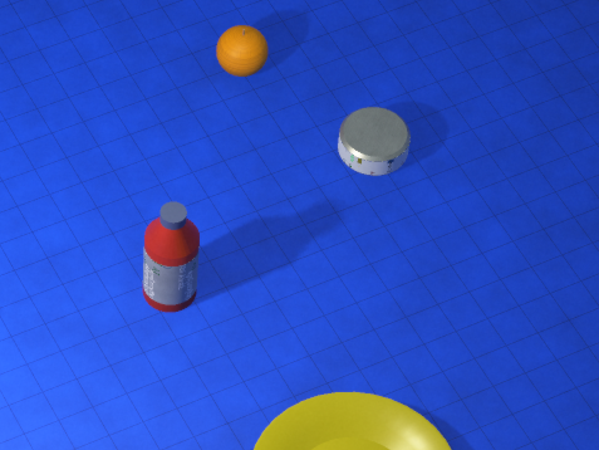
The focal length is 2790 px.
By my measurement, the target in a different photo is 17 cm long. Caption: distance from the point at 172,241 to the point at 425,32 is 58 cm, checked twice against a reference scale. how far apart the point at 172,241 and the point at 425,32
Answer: 58 cm.
